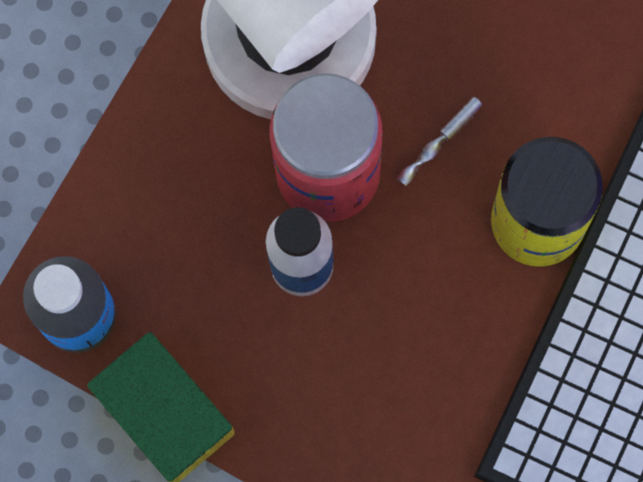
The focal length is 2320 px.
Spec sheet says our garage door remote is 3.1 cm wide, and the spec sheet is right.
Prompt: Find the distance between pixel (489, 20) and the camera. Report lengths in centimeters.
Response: 165

